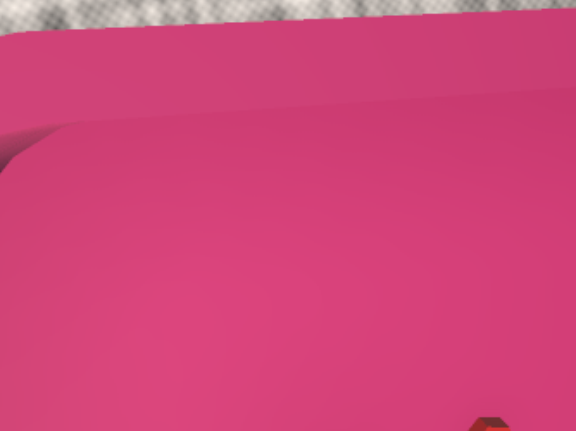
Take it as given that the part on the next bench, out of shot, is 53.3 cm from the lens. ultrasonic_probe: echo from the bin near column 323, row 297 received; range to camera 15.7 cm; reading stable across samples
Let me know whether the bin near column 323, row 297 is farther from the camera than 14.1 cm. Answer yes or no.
Yes
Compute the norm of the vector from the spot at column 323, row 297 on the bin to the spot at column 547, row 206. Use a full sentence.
The direct distance between the spot at column 323, row 297 on the bin and the spot at column 547, row 206 works out to 6.7 cm.
